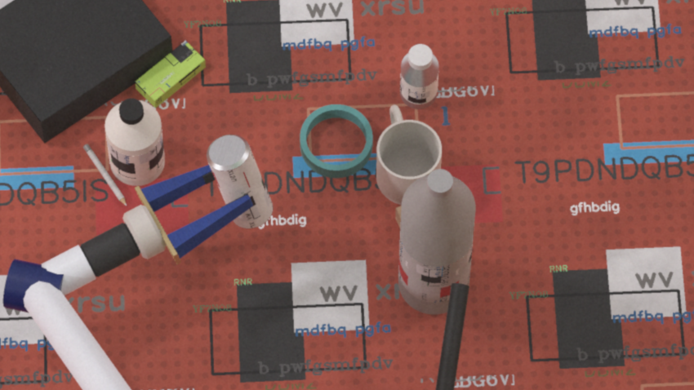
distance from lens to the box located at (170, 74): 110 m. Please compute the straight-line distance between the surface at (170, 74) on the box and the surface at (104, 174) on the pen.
0.15 m

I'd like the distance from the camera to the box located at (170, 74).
About 4.67 m, going by the photo. Is 110 m a typo?

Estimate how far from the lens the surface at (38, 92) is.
4.62 m

